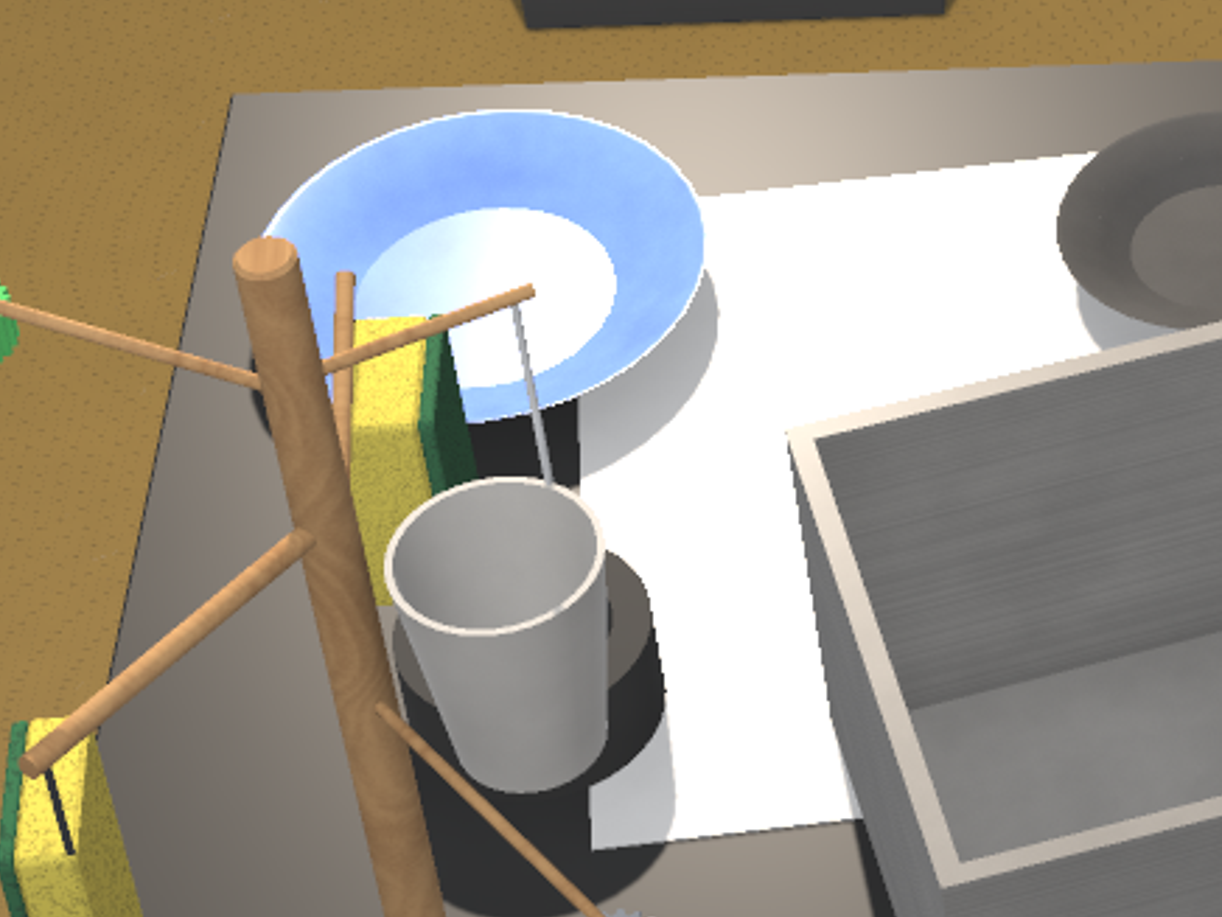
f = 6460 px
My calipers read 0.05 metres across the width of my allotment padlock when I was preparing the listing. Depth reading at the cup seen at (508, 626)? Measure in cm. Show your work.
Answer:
Actual size ≈ 7.1 cm
Opposite edges: (411, 637), (605, 633)
Size in pixels = √((605 − 411)² + (637 − 633)²) = 194 px
Depth = focal length × actual size / size in pixels = 6460 × 7.1 / 194 = 236.4 cm
